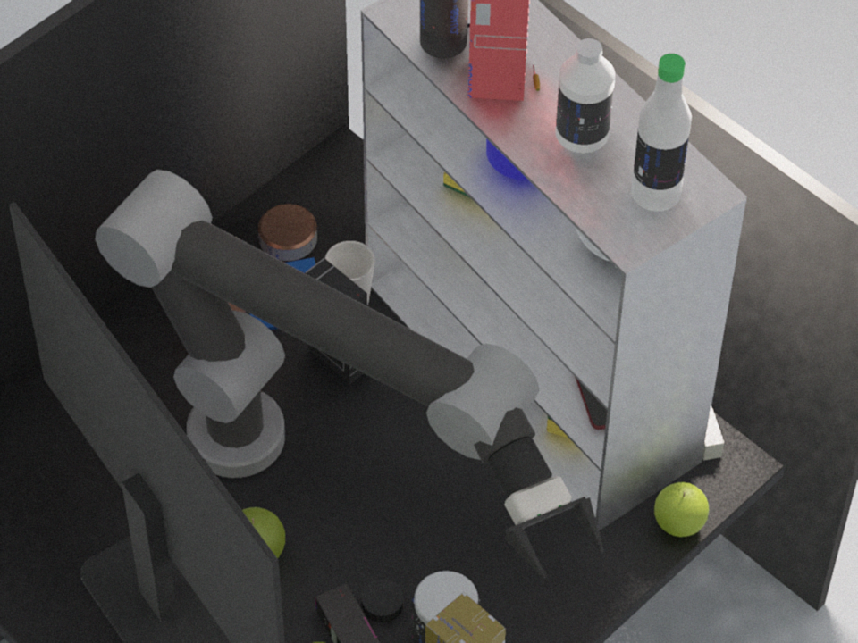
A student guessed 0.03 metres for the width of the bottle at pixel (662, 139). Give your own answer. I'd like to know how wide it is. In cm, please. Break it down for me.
Distance from the camera ≈ 297.1 cm
Edges: (638, 128), (688, 135)
Span in pixels = √((688 − 638)² + (135 − 128)²) = 50 px
Focal length ≈ 2580 px
Physical span = distance from the camera × span in pixels ÷ focal length = 297.1 × 50 ÷ 2580 = 5.8 cm
